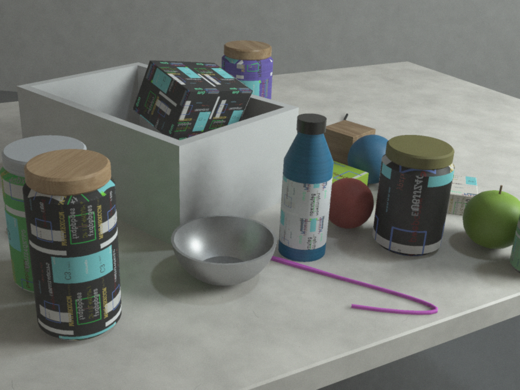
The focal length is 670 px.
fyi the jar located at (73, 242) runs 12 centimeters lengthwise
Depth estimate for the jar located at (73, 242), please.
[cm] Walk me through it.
True size ≈ 12.0 cm (given)
Endpoints: (66, 149), (77, 340)
Size in the image = √((77 - 66)² + (340 - 149)²) = 191 px
Distance = focal length × true size / size in the image = 670 × 12.0 / 191 = 42.1 cm
